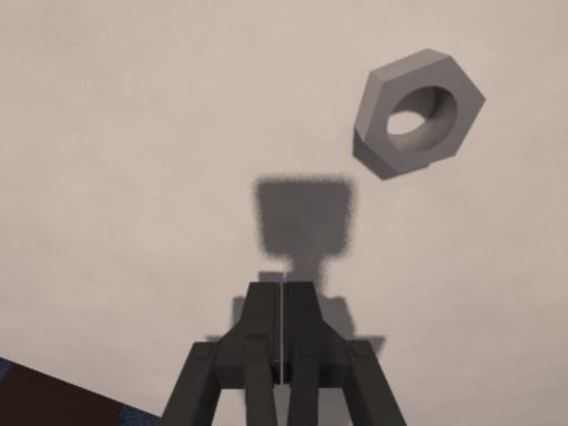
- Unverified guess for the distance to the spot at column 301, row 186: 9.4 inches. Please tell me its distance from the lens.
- 3.9 inches
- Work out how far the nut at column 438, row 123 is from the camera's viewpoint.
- 3 inches
